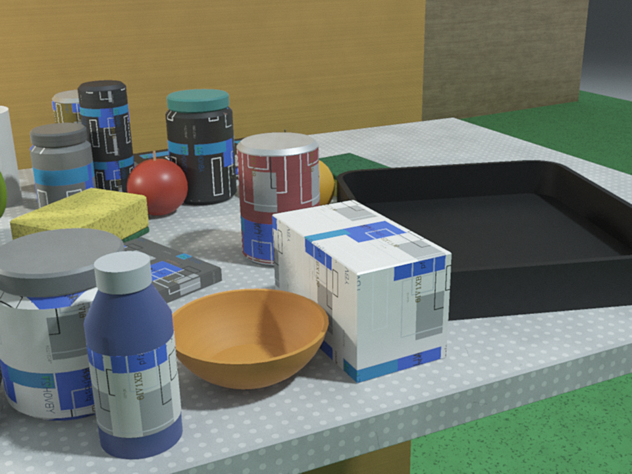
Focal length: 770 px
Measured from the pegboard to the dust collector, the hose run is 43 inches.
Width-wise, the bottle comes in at 1.9 inches.
